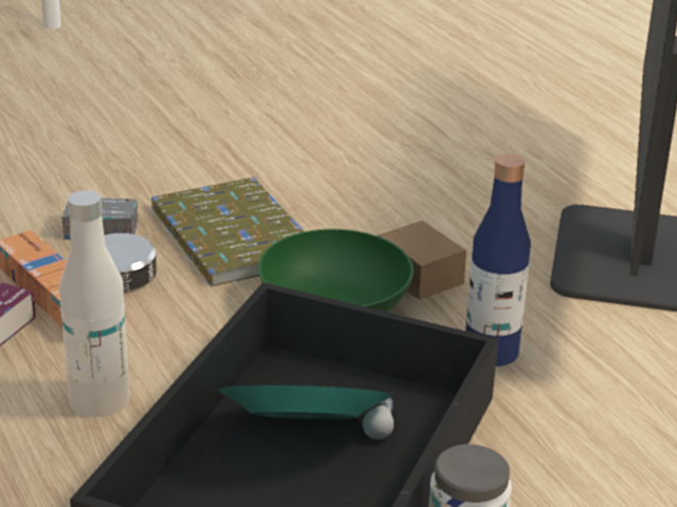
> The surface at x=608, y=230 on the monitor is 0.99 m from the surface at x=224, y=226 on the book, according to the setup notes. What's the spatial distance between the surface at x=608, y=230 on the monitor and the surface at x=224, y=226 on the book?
0.99 m
